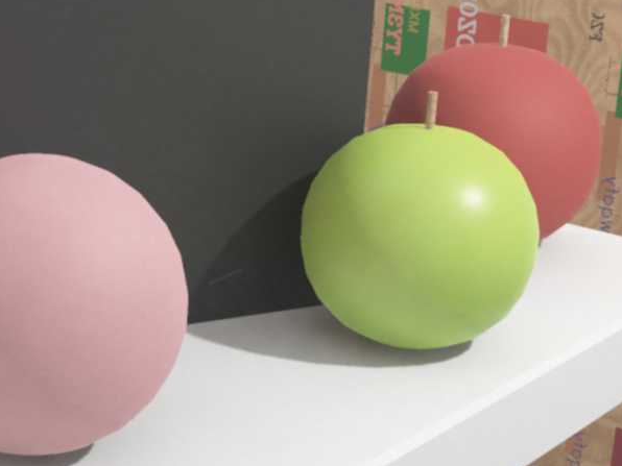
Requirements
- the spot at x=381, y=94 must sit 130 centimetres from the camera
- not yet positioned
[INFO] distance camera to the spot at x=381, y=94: 104.8 centimetres
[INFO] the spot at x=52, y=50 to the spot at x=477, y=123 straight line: 15.6 centimetres
